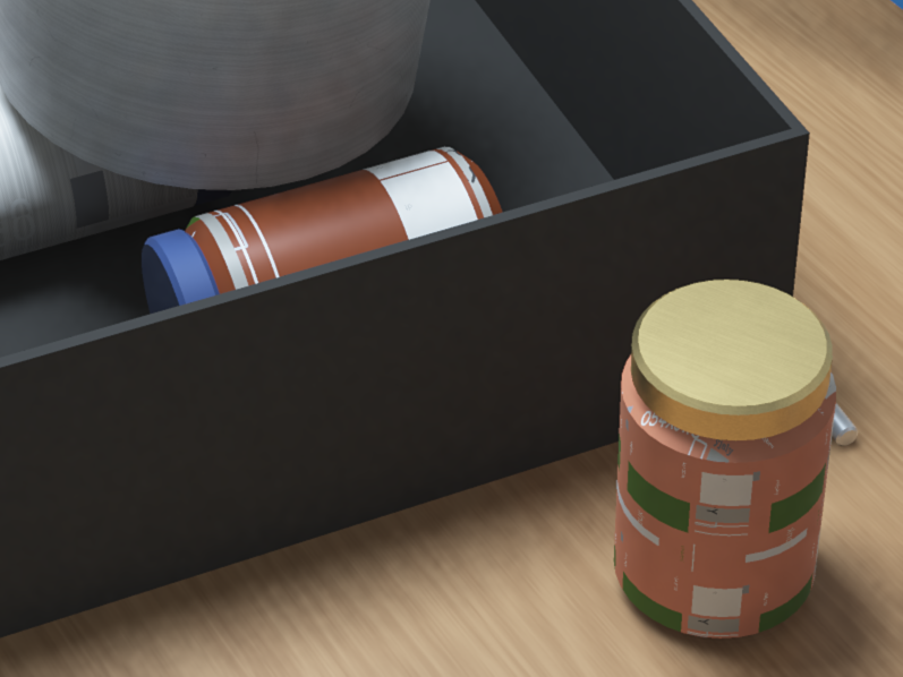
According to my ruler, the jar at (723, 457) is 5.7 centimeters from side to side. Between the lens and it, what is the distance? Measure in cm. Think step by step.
True size = 5.7 cm (from the question)
Edges: (619, 454), (827, 463)
Apparent size = √((827 − 619)² + (463 − 454)²) = 208 px
Focal length ≈ 2570 px
Distance from the camera = focal length × true size ÷ apparent size = 2570 × 5.7 ÷ 208 = 70.4 cm
